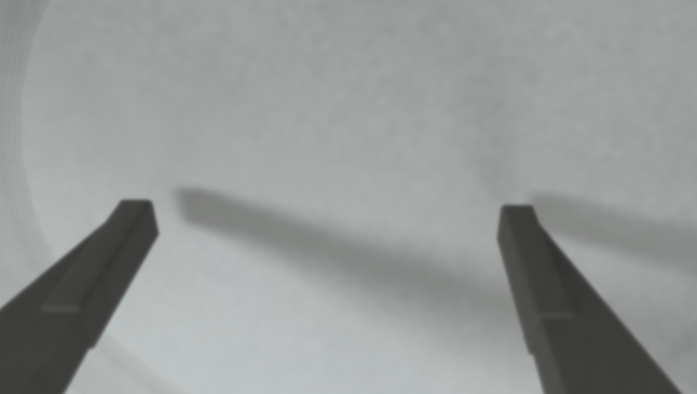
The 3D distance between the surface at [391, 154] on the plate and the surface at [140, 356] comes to 3.2 inches.
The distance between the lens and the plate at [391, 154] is 4.4 inches.
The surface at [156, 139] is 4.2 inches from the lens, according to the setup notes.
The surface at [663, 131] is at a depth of 3.9 inches.
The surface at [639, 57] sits 3.6 inches from the camera.
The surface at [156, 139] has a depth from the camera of 4.2 inches.
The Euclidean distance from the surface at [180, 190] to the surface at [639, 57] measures 3.3 inches.
